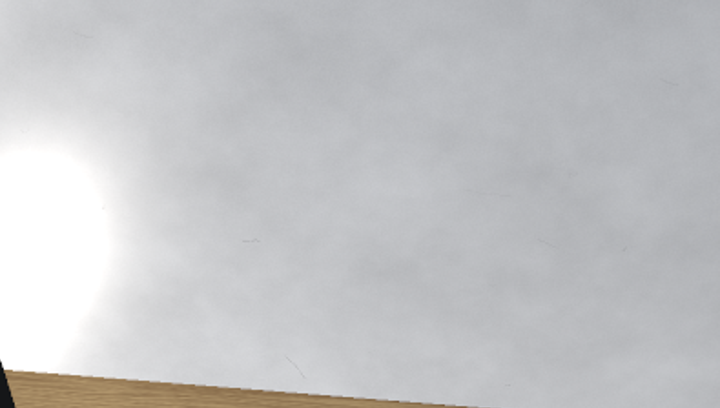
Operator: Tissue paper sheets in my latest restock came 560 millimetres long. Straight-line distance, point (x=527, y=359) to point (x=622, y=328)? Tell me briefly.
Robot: Going straight from point (x=527, y=359) to point (x=622, y=328) covers 48 millimetres.
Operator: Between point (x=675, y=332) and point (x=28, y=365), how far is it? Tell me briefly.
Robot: The segment joining point (x=28, y=365) and point (x=675, y=332) has a length of 314 millimetres.
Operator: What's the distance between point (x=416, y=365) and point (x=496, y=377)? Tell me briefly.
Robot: A string stretched from point (x=416, y=365) to point (x=496, y=377) would measure 40 millimetres.
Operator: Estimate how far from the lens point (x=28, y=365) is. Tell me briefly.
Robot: The z-distance from the camera to point (x=28, y=365) is 521 millimetres.
